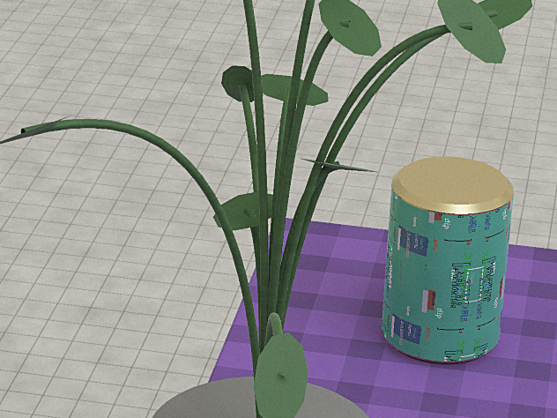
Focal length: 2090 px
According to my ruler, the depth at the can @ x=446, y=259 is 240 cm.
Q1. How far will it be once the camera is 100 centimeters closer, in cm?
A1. 140 centimeters

